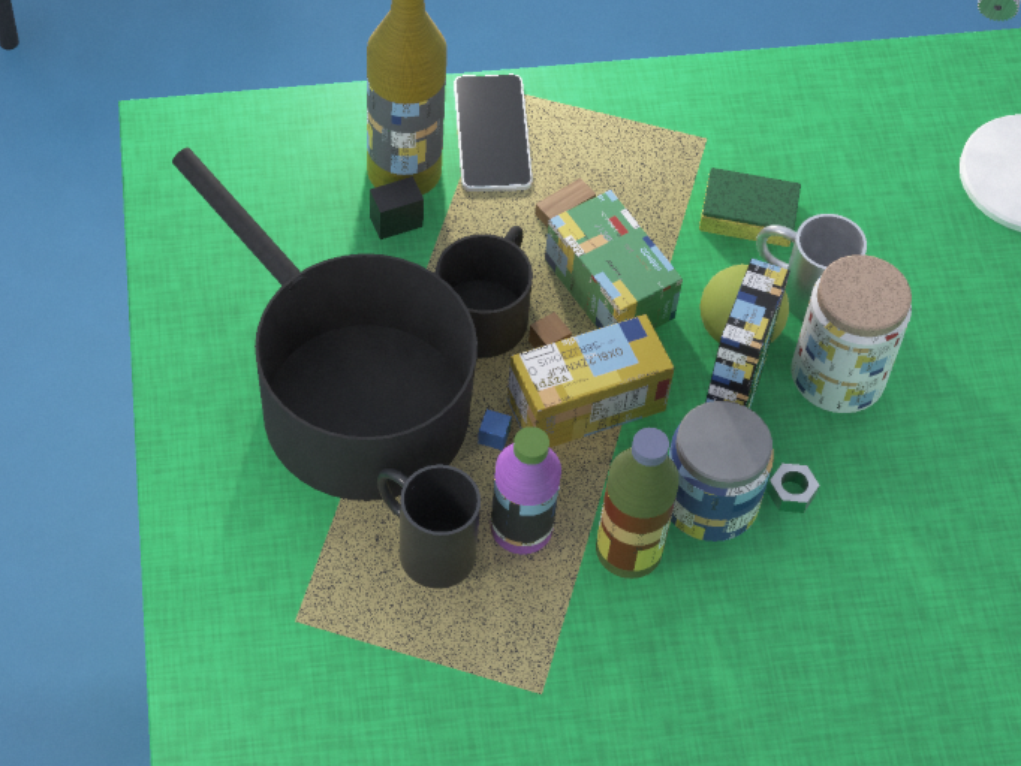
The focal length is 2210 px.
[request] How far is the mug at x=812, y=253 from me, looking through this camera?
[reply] 7 ft
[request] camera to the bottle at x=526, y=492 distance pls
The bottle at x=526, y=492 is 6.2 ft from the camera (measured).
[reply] 6.2 ft
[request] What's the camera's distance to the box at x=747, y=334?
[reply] 6.2 ft
